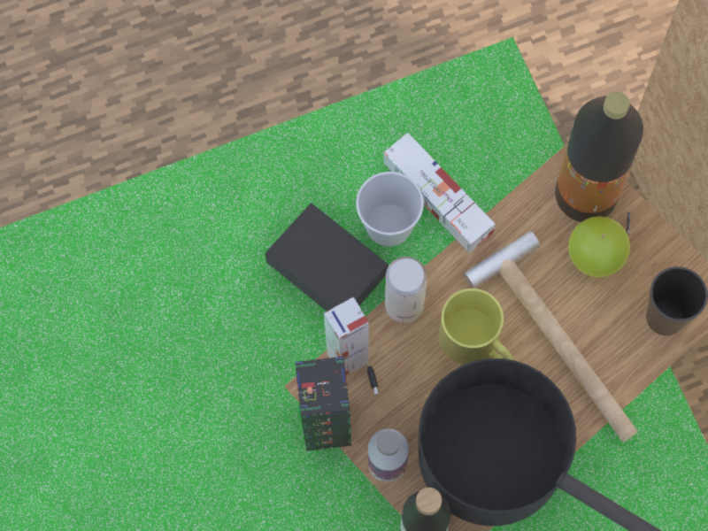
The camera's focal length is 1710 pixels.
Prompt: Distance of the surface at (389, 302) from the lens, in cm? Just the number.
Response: 226

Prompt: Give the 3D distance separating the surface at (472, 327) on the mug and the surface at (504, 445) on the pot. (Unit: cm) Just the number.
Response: 17

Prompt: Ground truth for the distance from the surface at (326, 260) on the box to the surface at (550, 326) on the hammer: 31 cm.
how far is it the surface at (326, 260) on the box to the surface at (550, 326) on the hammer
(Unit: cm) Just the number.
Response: 31

